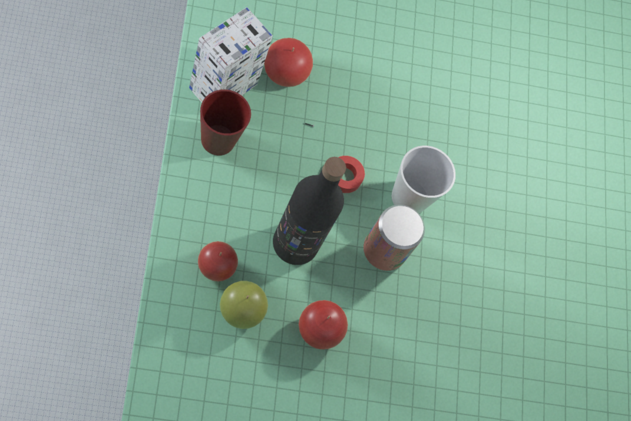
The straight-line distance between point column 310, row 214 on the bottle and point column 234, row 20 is 0.35 m.
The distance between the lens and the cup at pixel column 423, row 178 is 1.92 m.
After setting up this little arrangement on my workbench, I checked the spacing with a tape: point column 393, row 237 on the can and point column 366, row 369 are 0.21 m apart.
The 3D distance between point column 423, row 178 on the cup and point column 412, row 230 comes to 0.16 m.
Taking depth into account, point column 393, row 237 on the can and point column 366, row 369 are 0.21 m apart.
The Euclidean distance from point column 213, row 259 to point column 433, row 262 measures 0.37 m.
